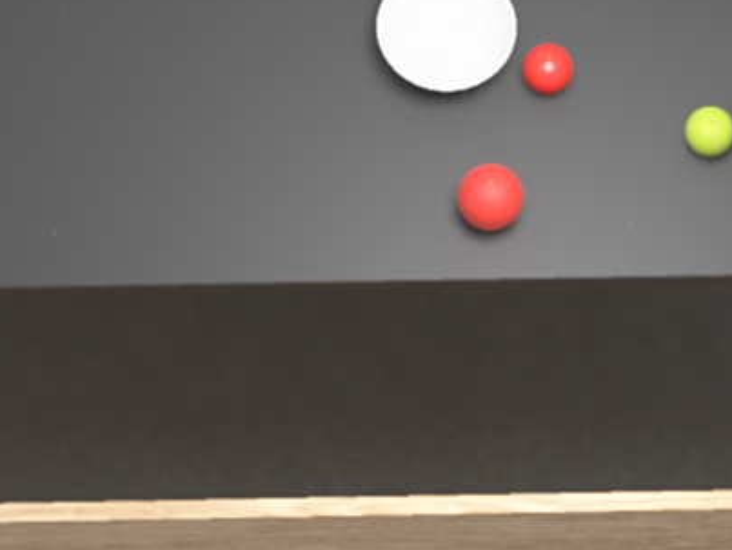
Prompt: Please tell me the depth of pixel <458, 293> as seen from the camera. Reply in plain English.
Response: The distance from the camera to pixel <458, 293> is 4.33 m.

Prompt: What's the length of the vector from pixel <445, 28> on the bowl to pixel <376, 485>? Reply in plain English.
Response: The straight-line distance between pixel <445, 28> on the bowl and pixel <376, 485> is 0.88 m.

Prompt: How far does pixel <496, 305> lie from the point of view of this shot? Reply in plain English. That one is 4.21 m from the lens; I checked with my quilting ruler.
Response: The z-distance from the camera to pixel <496, 305> is 4.21 m.

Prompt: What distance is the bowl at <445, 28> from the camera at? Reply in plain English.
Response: The camera sees the bowl at <445, 28> at a depth of 3.51 m.

